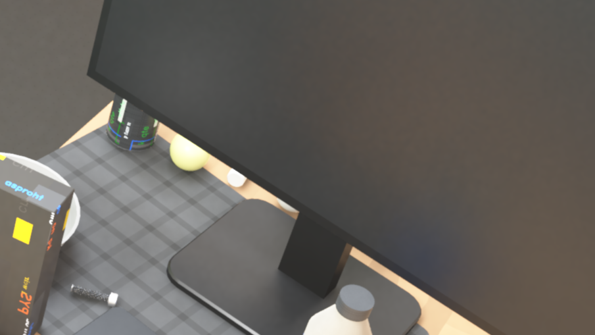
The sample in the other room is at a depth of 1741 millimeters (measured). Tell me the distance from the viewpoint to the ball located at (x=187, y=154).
1449 millimeters

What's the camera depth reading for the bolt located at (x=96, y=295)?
1291 millimeters

